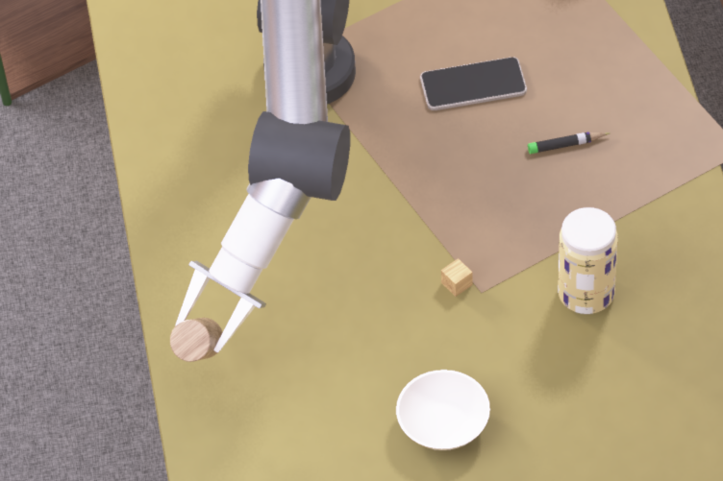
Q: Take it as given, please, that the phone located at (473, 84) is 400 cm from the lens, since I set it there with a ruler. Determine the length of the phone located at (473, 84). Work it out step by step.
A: Depth: about 400.0 cm (as stated)
Edge pixels: (424, 91), (522, 75)
Span in pixels = sqrt((522 - 424)^2 + (91 - 75)^2) = 99 px
Focal length: about 2670 px
Real span = depth * span in pixels / focal length = 400.0 * 99 / 2670 = 14.8 cm
